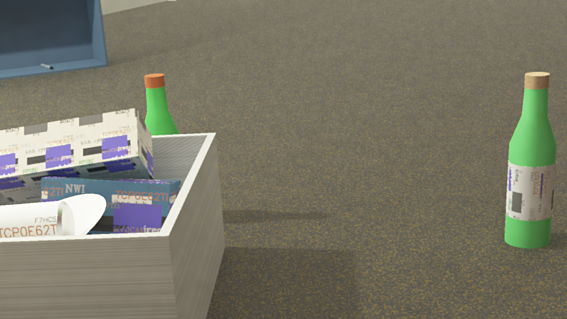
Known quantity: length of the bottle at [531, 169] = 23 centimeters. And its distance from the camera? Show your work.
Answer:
Physical span ≈ 23.0 cm (given)
Endpoints: (526, 248), (538, 72)
Span in the image = √((538 - 526)² + (248 - 72)²) = 176 px
Focal length ≈ 810 px
Depth = focal length × physical span / span in the image = 810 × 23.0 / 176 = 105.9 cm
